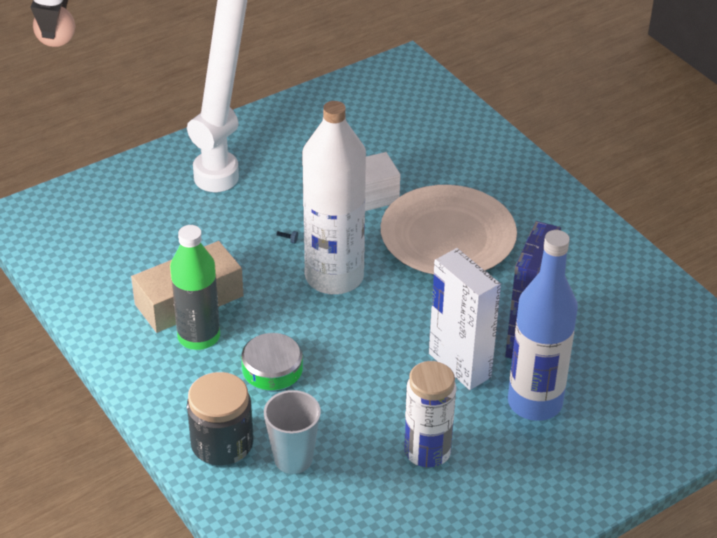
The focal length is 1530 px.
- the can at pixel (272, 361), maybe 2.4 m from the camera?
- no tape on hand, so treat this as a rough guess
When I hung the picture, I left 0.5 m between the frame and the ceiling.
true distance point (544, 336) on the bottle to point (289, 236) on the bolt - 0.5 m
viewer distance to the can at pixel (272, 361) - 2.1 m
